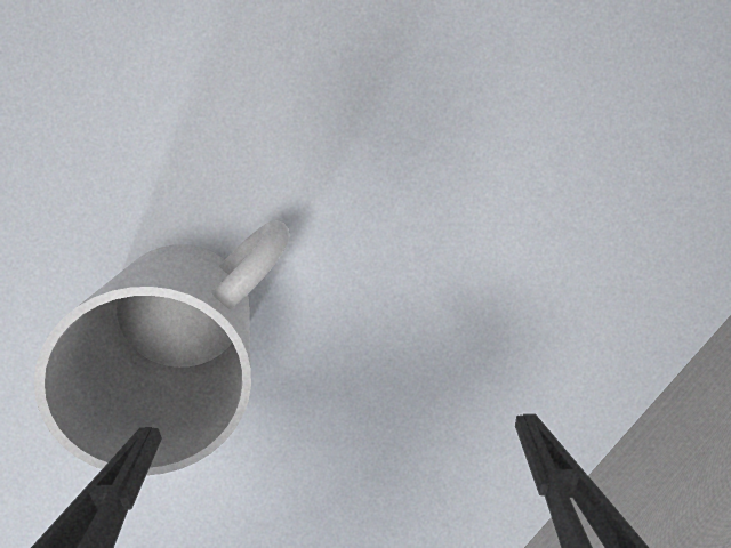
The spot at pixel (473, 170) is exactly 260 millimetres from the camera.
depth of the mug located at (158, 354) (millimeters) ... 237
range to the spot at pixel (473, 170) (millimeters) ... 260
